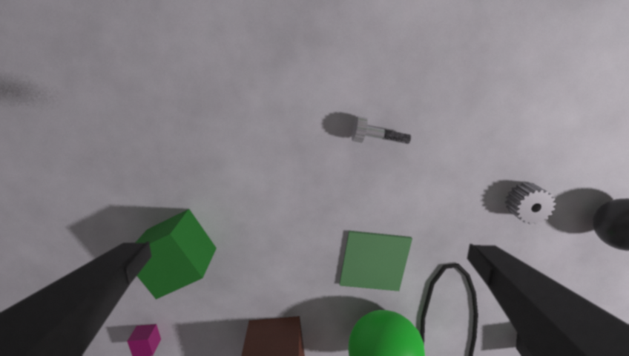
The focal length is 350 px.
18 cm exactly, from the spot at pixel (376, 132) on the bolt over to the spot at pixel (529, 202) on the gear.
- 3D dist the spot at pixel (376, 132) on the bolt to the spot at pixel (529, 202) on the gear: 18 cm
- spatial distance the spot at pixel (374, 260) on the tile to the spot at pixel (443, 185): 12 cm
